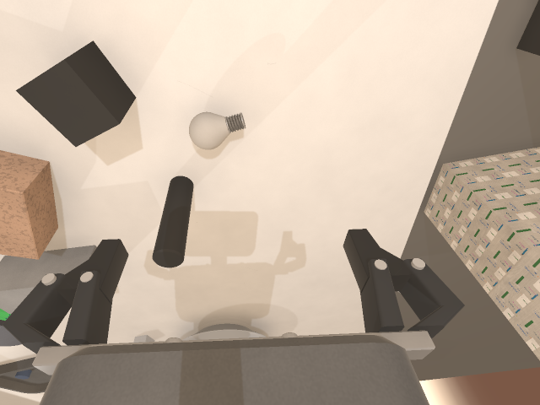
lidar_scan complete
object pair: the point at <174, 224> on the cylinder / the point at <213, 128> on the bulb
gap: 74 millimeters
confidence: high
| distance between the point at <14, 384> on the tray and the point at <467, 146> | 1600 millimeters |
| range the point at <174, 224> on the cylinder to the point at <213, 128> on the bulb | 74 millimeters |
